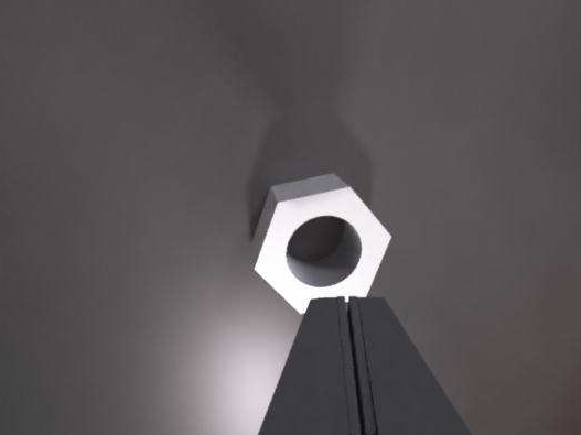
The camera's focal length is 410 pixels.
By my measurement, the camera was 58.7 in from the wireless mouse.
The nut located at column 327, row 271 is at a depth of 5.6 in.
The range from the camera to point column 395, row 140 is 5.6 in.
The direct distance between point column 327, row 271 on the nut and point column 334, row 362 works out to 2.2 in.
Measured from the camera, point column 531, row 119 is 5.8 in away.
